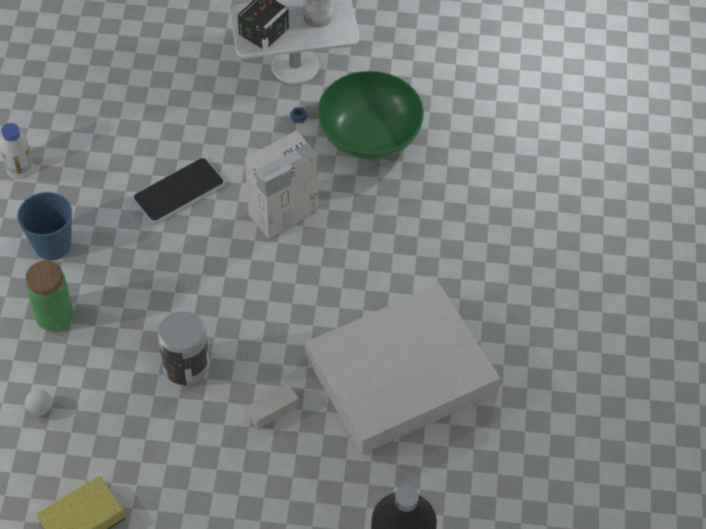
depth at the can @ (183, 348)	238 centimetres.
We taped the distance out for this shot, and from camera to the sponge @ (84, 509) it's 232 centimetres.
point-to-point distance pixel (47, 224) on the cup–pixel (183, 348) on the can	40 centimetres.
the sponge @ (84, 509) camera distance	232 centimetres.
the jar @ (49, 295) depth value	244 centimetres.
